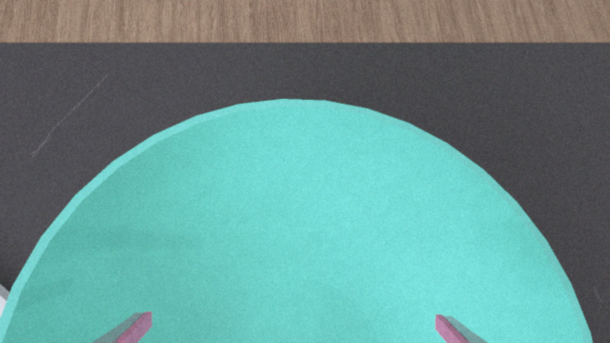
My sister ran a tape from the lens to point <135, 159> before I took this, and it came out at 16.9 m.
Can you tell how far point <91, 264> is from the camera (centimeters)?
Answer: 17.4cm
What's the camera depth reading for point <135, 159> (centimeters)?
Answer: 16.9 m can't be right. It looks like about 16.9cm.
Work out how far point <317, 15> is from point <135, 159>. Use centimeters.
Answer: 127.4cm
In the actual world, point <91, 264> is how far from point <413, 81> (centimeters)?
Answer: 17.9cm
